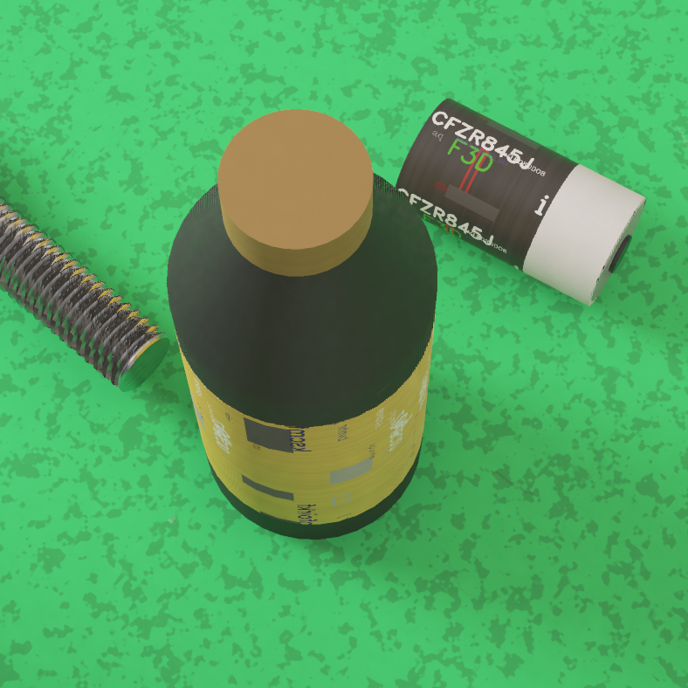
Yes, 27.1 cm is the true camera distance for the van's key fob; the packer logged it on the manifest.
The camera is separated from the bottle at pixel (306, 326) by 37.8 cm.
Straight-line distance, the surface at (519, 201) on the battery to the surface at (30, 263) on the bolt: 13.1 cm.
